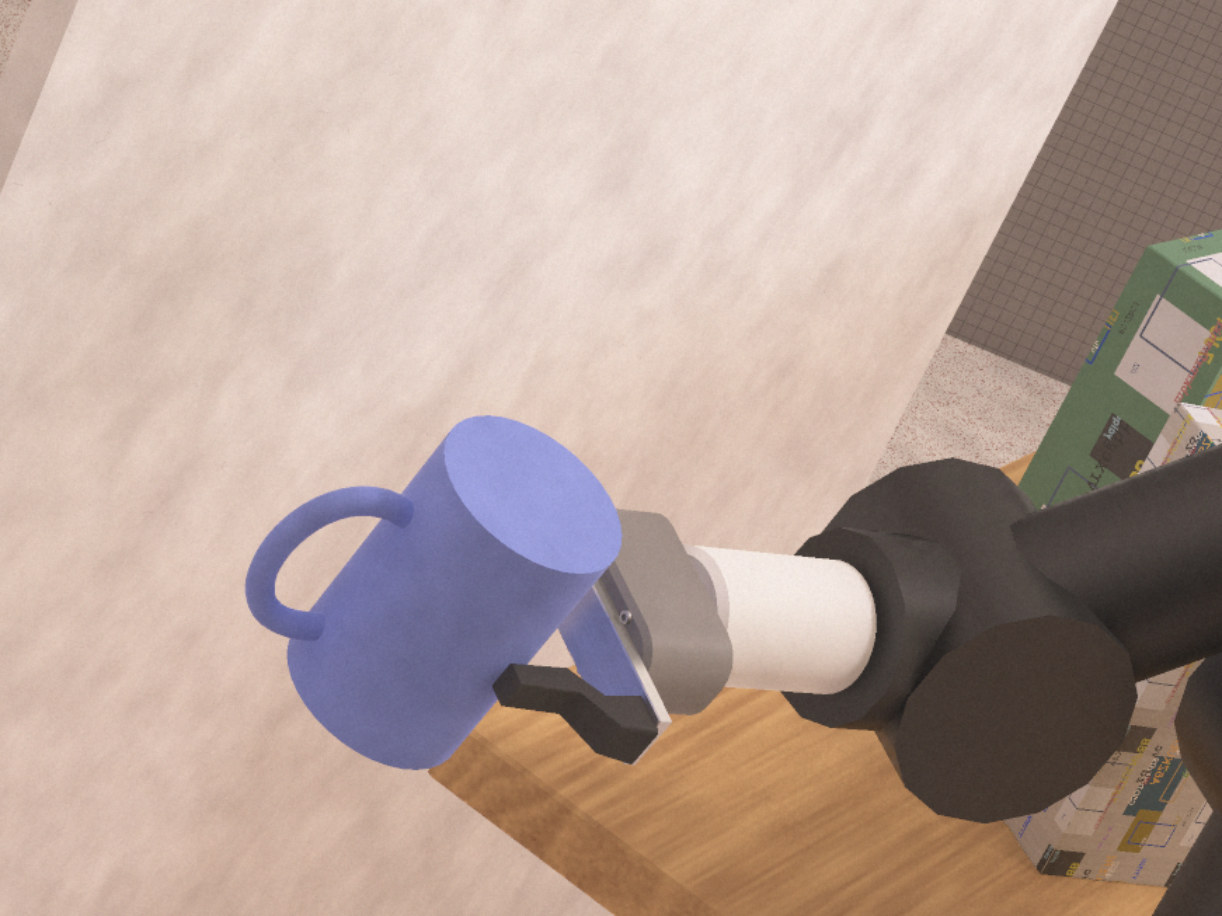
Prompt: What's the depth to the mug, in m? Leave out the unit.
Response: 1.5

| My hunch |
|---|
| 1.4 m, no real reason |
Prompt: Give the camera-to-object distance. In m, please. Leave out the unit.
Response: 1.5

